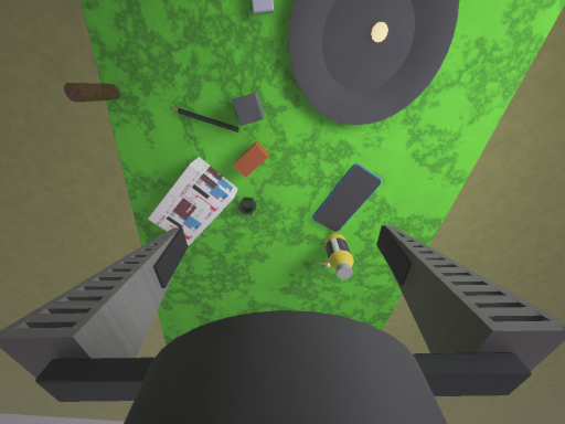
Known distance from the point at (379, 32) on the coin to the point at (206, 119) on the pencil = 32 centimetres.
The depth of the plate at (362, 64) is 36.9 centimetres.
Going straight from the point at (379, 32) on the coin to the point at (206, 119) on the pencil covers 32 centimetres.
